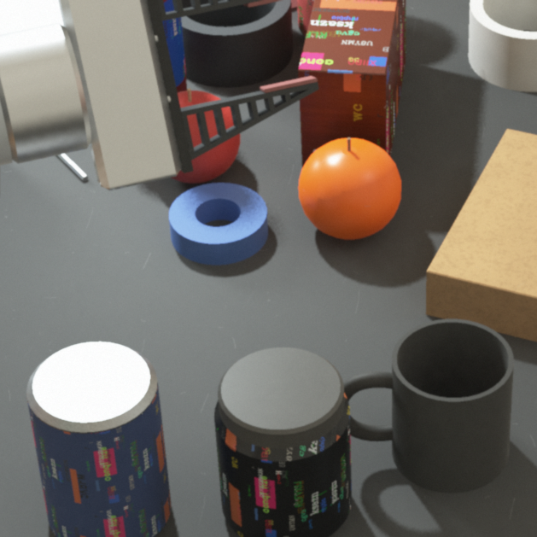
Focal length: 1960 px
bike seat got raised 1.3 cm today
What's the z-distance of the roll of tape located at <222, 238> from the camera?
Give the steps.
Actual span ≈ 6.7 cm
Edge pixels: (170, 226), (266, 220)
Span in the image = sqrt((266 - 170)^2 + (226 - 220)^2) = 96 px
Depth = focal length * actual span / span in the image = 1960 * 6.7 / 96 = 136.8 cm
